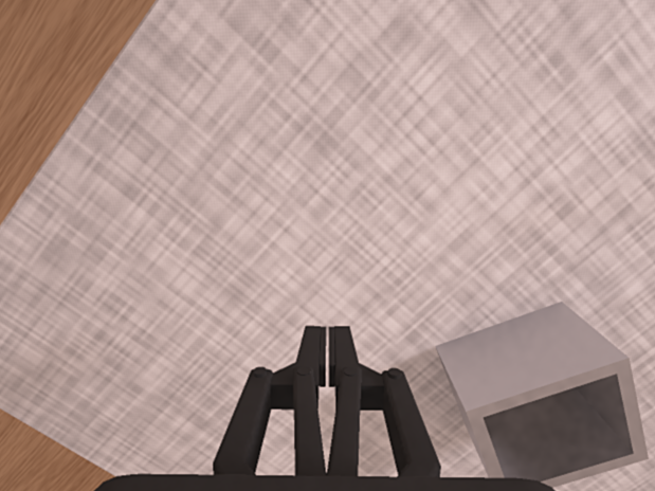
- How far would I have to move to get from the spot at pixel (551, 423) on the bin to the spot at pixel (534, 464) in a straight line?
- 1.4 inches.
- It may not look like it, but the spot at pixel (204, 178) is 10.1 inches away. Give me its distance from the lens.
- 10.1 inches.
